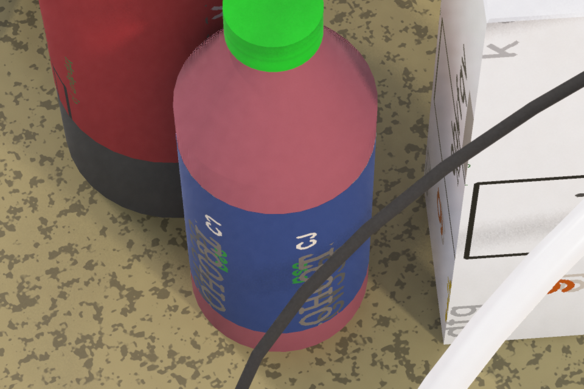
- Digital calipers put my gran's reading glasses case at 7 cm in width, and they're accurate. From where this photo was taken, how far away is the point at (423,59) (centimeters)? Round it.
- 79 cm
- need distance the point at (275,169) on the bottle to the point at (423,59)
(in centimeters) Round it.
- 18 cm
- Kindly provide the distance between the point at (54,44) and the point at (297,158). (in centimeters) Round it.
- 12 cm
